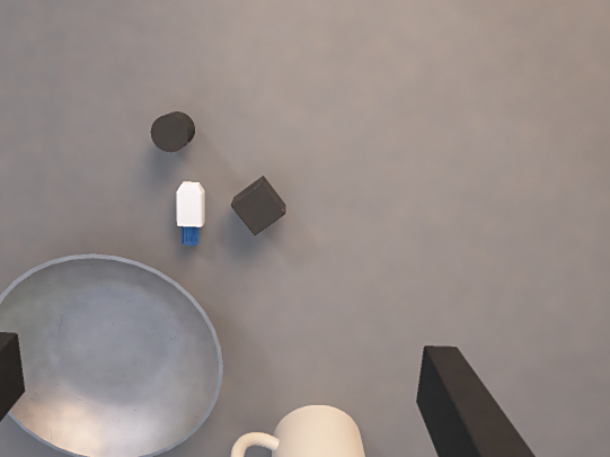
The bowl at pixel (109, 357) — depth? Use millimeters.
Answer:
410
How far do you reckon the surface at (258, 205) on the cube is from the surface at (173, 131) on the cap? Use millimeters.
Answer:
74
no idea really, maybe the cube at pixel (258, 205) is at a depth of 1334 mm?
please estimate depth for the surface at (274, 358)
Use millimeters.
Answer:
421
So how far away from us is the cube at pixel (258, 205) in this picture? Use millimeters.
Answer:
356
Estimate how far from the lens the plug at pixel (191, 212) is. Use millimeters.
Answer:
368
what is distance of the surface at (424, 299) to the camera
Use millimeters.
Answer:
412
